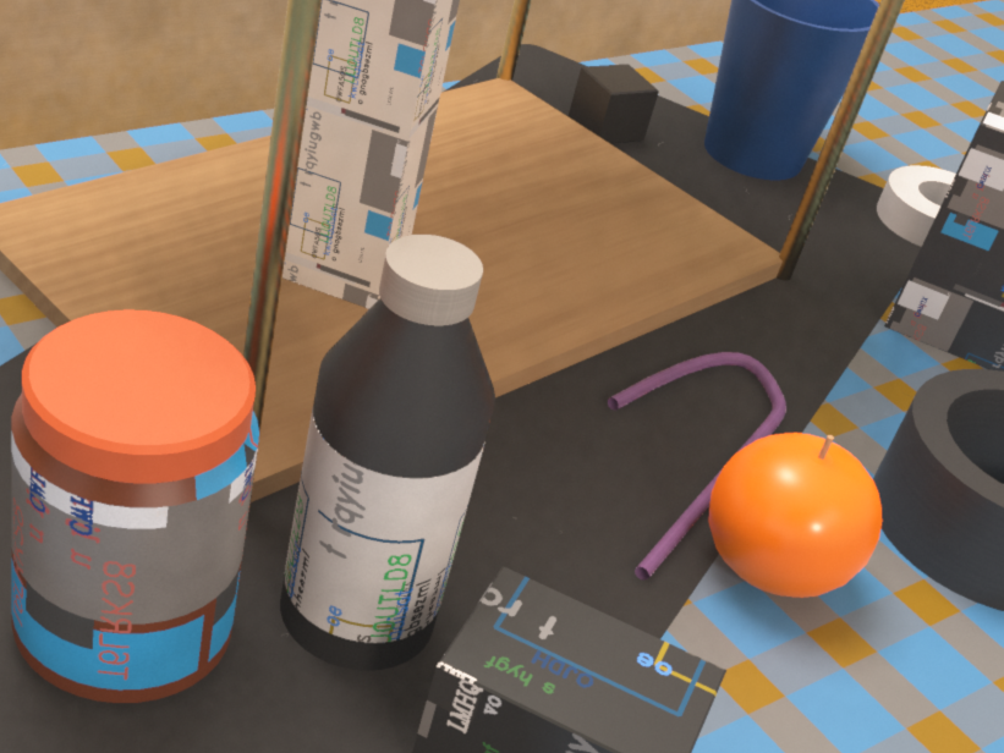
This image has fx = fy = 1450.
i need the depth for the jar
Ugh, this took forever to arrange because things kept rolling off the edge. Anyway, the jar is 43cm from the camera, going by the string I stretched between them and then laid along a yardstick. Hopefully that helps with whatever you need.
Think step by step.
Distance from the camera ≈ 43.0 cm (from the question)
Answer: 43.0 cm
